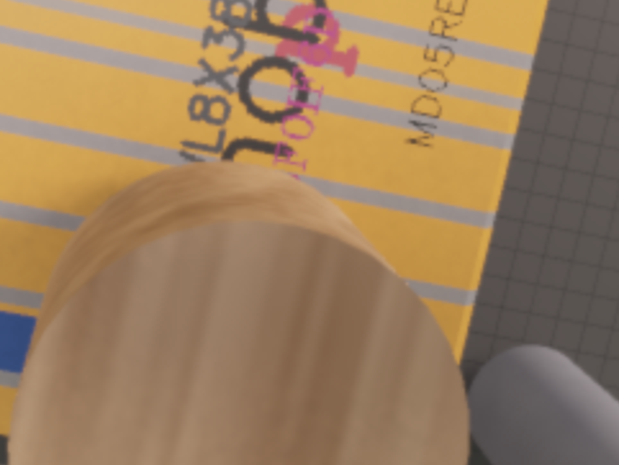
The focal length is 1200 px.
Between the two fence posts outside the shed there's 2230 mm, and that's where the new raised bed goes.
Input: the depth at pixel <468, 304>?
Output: 194 mm
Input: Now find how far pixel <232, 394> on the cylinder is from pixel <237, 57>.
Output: 59 mm
